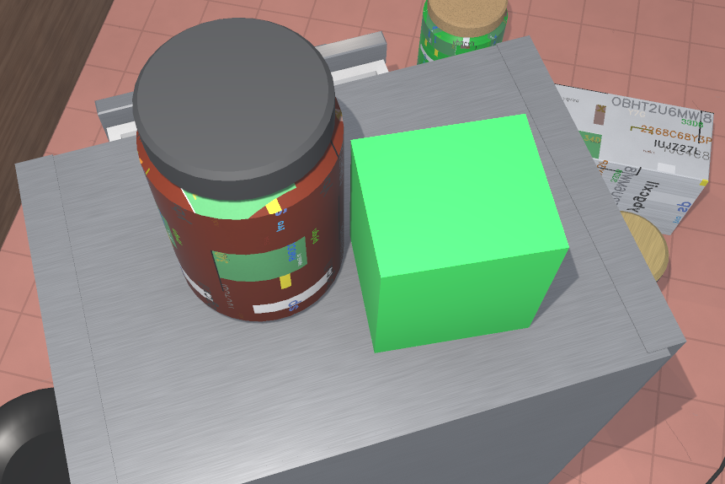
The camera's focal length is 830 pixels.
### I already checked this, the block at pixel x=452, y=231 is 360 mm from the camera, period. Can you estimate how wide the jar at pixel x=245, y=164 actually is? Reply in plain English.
81 mm

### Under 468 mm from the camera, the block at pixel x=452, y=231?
Yep.

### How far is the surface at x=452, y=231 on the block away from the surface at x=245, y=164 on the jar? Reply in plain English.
It comes to 97 mm.

